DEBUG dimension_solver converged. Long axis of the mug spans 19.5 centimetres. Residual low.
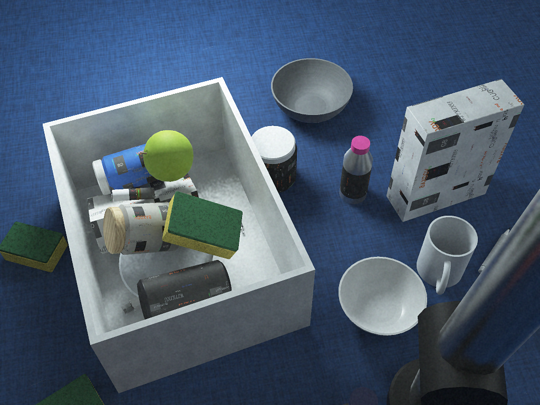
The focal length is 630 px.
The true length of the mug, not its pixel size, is 19.5 centimetres.
